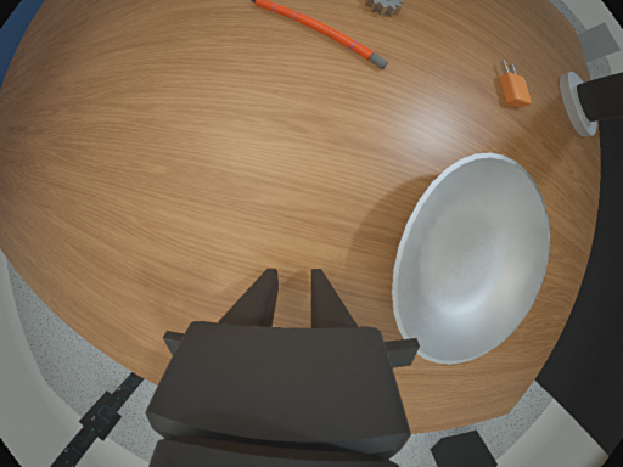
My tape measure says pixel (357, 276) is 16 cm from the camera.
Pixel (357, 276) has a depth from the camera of 16 cm.
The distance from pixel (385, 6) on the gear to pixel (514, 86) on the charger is 13 cm.
